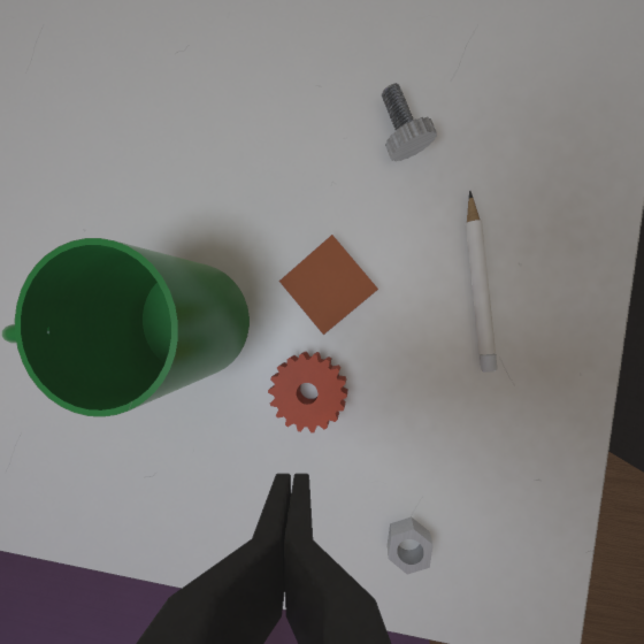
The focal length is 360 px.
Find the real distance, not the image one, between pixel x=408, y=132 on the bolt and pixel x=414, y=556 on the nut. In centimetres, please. Approx. 25.7 cm.
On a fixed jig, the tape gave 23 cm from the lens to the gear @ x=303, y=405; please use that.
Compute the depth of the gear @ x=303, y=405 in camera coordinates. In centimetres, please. 23 cm.
